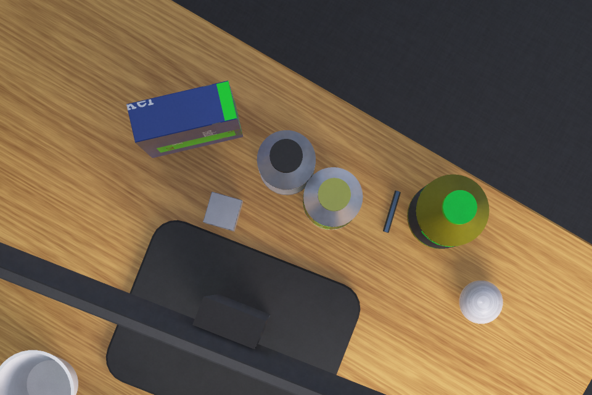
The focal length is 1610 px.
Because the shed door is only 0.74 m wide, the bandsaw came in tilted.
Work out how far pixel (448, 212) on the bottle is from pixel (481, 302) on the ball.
0.18 m
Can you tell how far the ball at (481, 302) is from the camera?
1.56 m
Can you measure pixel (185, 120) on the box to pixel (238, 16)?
0.83 m
